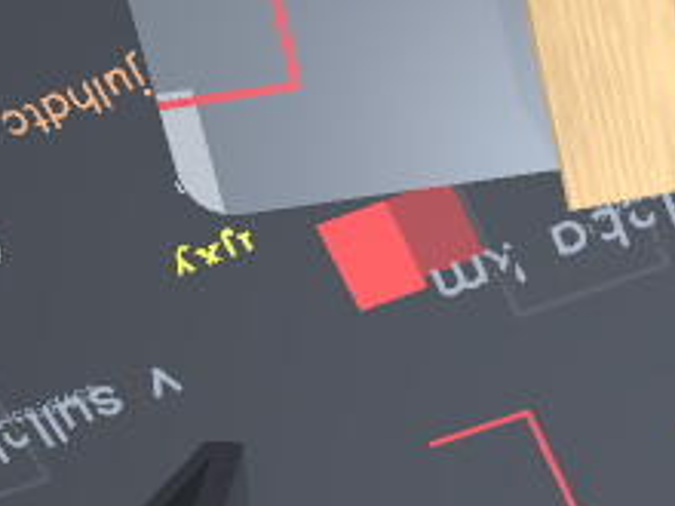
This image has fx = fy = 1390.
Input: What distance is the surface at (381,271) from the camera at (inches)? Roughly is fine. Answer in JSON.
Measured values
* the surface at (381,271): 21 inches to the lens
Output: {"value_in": 21}
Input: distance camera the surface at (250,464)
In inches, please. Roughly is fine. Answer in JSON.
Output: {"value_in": 23}
